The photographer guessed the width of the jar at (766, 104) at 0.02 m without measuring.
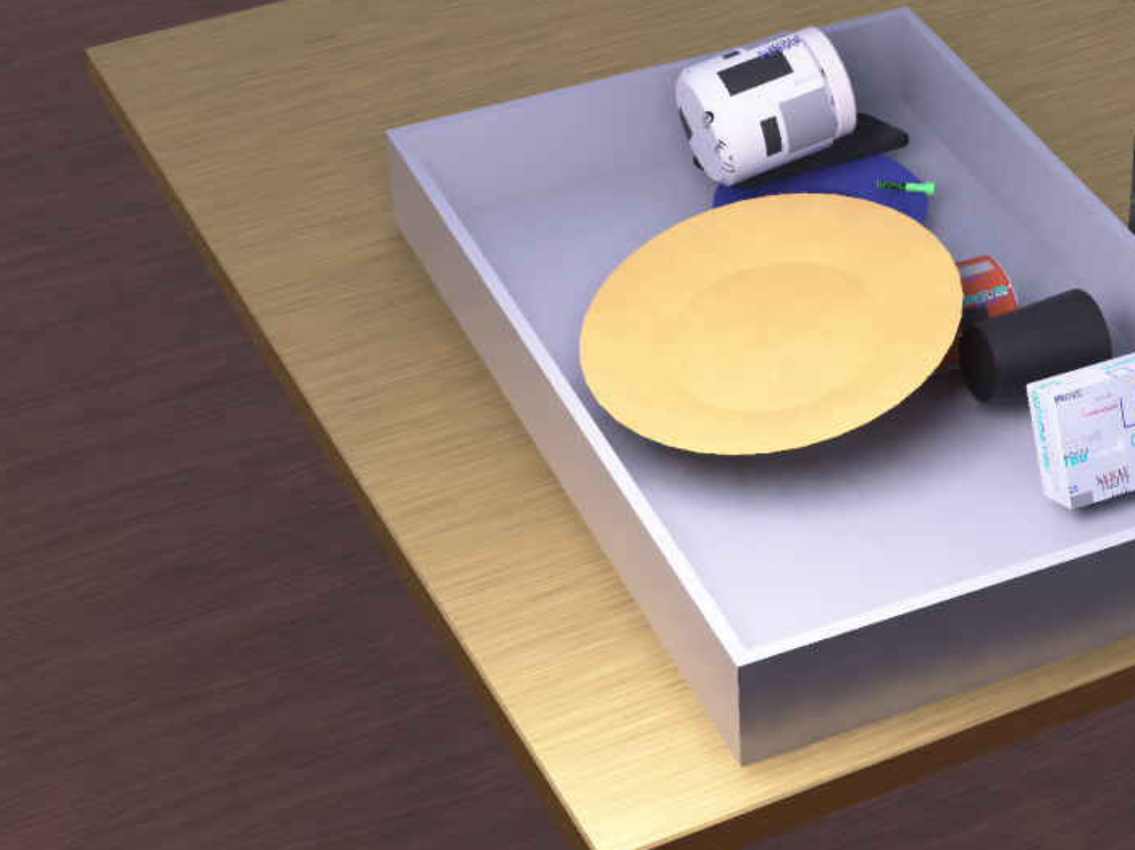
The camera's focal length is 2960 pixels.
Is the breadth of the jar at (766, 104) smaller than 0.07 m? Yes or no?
no
